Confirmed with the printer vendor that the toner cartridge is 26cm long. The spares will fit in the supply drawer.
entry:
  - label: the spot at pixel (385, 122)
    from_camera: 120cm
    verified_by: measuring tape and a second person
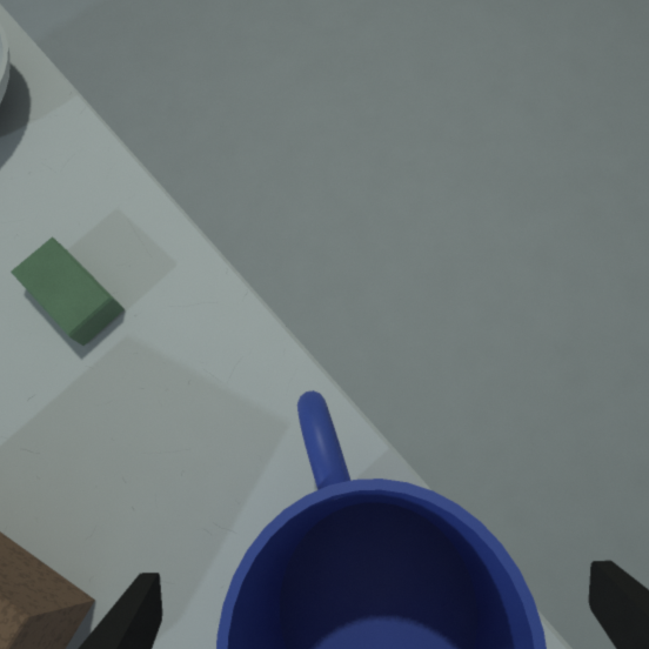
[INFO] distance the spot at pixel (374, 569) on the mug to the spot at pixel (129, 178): 24cm
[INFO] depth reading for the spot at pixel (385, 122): 120cm
